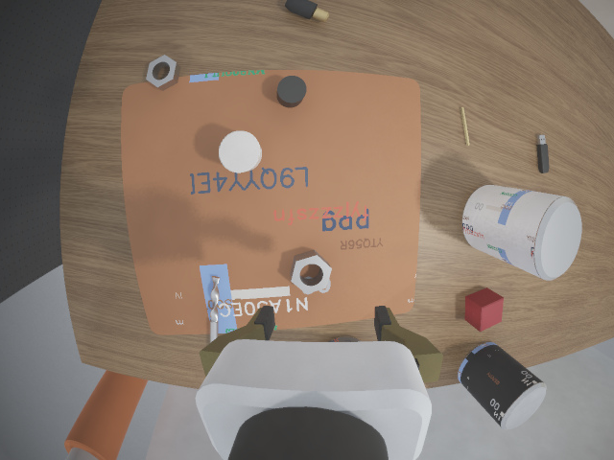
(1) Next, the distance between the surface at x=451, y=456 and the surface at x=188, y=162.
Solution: Roughly 0.81 metres.
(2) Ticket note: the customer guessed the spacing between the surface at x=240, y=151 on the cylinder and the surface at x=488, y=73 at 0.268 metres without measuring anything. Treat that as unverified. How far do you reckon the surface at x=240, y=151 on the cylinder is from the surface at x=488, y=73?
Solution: Roughly 0.276 metres.
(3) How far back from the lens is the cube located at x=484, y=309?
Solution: Roughly 0.268 metres.
